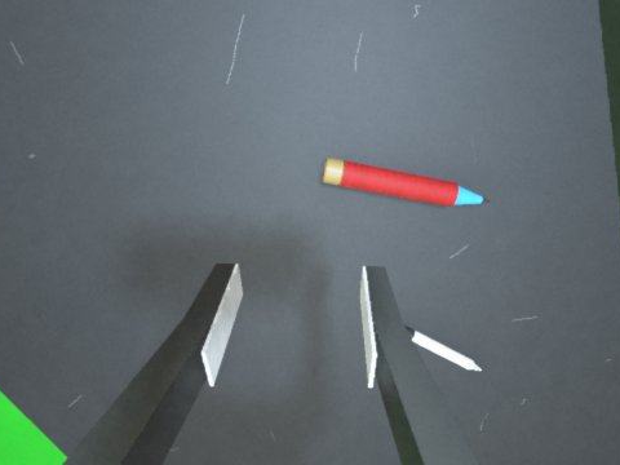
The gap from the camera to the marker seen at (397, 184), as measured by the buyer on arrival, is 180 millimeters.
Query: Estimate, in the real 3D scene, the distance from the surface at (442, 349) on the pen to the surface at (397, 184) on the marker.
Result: about 120 millimeters
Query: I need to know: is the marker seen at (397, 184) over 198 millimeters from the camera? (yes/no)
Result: no
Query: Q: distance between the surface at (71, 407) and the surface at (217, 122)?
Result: about 219 millimeters
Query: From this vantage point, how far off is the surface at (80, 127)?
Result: about 185 millimeters
